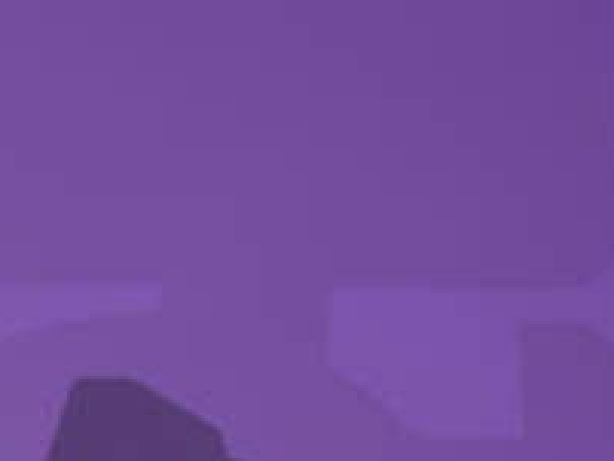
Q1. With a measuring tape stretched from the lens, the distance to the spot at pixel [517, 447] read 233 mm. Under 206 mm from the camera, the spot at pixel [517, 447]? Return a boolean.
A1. false

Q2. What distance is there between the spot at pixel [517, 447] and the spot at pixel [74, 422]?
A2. 69 mm

